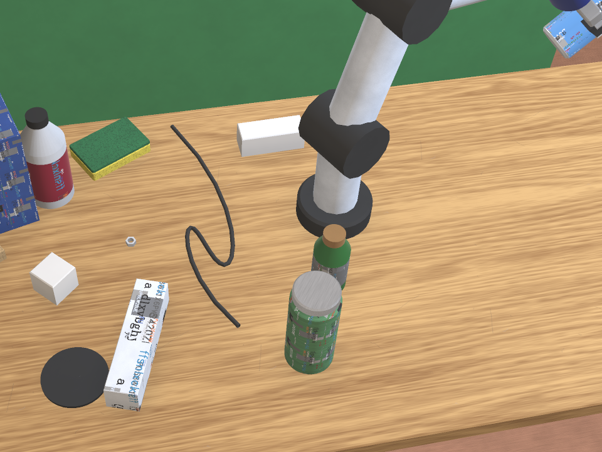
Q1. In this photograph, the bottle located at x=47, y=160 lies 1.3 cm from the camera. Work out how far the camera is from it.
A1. I think there's been a mix-up: it looks like 1.33 metres, not 1.3 cm.

